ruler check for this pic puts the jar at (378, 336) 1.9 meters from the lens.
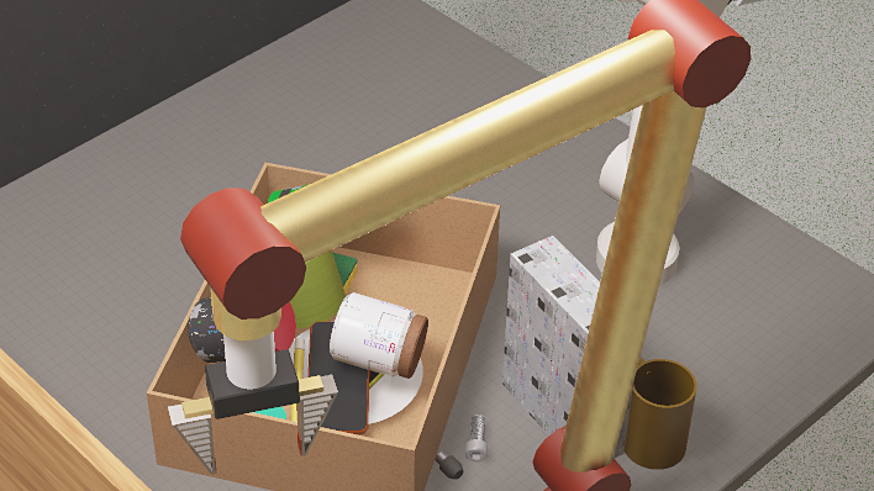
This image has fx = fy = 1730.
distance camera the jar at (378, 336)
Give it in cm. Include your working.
Depth ≈ 190.0 cm (as stated)
So the depth is 190.0 cm.
